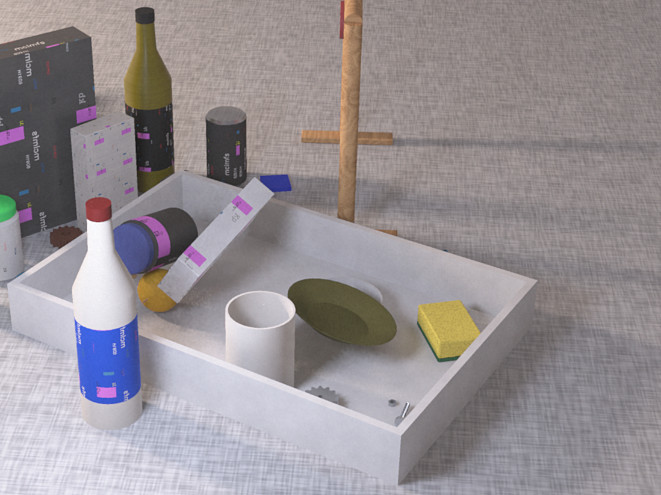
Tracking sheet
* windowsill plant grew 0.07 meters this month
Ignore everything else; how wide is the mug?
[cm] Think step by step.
Distance from the camera ≈ 170.5 cm
Edges: (226, 339), (294, 339)
Apparent span = 294 - 226 = 68 px
Focal length ≈ 1360 px
Physical span = distance from the camera * apparent span / focal length = 170.5 * 68 / 1360 = 8.5 cm
